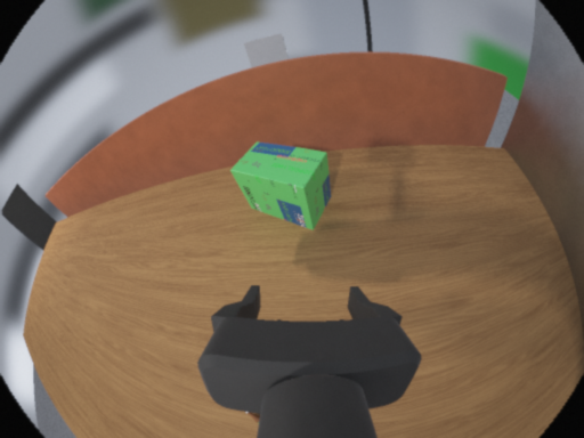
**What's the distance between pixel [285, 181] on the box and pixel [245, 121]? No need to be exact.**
It's about 26 cm.

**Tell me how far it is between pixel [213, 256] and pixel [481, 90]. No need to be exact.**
Estimated: 65 cm.

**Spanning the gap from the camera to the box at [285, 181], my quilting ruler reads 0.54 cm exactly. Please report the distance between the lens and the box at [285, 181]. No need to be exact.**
It looks closer to 22 cm, so I'd double-check that 0.54 cm.

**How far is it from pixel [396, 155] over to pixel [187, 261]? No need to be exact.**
About 40 cm apart.

